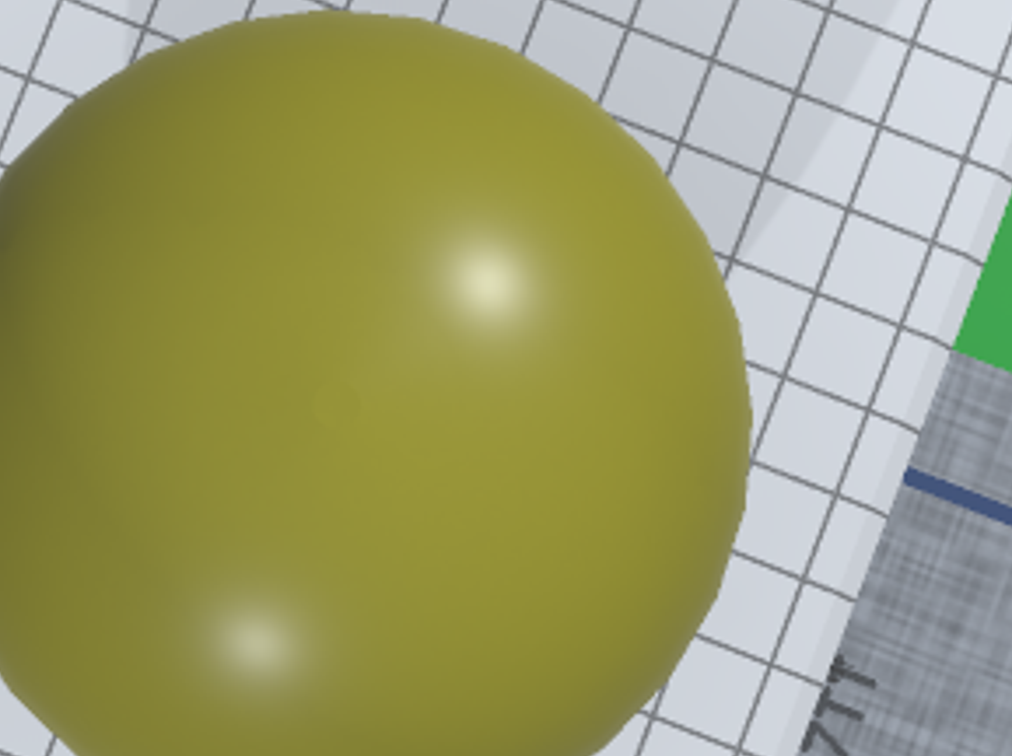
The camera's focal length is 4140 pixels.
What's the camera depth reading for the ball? 30 centimetres
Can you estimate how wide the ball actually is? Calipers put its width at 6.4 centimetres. 6.4 centimetres
